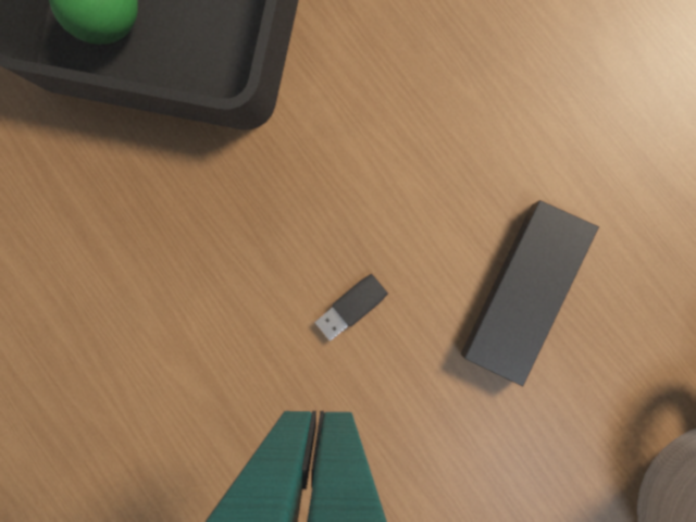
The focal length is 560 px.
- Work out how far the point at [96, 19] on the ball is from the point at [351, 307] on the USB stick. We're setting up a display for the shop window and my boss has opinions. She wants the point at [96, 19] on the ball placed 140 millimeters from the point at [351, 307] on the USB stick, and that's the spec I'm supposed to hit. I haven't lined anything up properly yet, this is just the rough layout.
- The direct distance between the point at [96, 19] on the ball and the point at [351, 307] on the USB stick works out to 181 millimeters.
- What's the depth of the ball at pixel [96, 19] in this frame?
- The distance from the camera to the ball at pixel [96, 19] is 262 millimeters.
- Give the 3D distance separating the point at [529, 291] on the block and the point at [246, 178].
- The direct distance between the point at [529, 291] on the block and the point at [246, 178] works out to 150 millimeters.
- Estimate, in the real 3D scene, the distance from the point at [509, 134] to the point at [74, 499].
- The direct distance between the point at [509, 134] and the point at [74, 499] works out to 290 millimeters.
